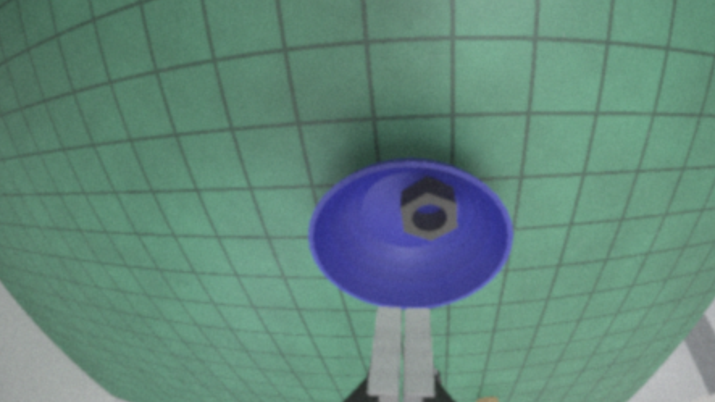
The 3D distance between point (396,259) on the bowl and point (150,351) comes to 417mm.
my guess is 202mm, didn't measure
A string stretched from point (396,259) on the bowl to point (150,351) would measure 417mm.
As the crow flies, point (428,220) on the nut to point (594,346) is 292mm.
